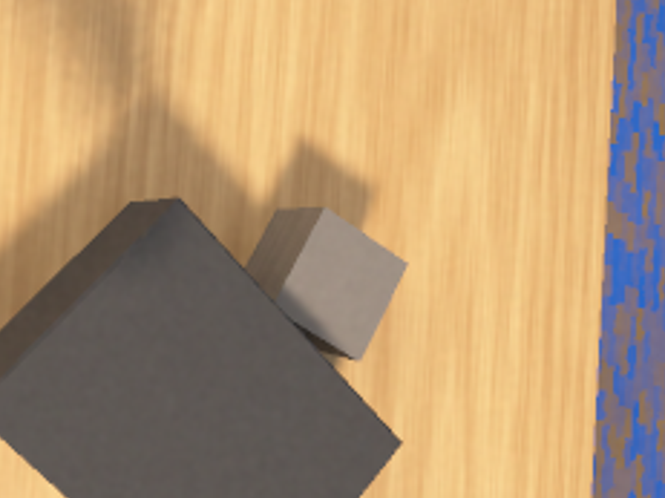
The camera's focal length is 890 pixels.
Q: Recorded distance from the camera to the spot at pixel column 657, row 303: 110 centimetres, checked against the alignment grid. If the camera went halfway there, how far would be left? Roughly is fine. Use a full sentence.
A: It works out to 55 centimetres.
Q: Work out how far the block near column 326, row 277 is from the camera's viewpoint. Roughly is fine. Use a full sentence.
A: The block near column 326, row 277 has a depth from the camera of 19 centimetres.
